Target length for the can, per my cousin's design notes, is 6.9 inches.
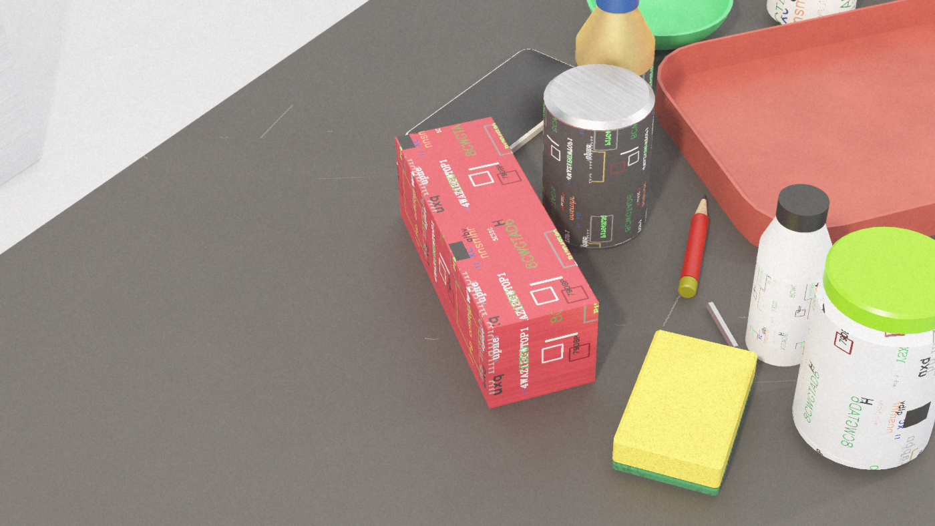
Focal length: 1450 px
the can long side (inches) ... 5
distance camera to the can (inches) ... 37.4
